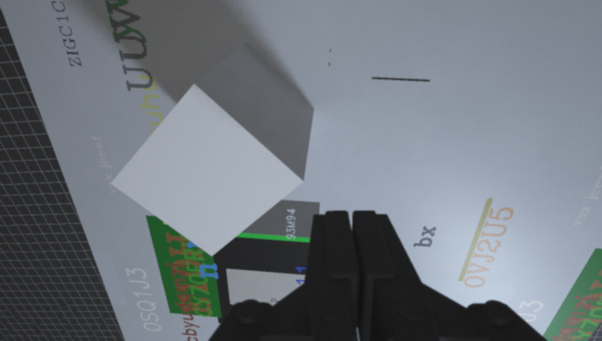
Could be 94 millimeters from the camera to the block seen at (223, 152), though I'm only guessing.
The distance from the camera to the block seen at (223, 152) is 124 millimeters.
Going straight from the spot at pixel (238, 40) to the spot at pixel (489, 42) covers 127 millimeters.
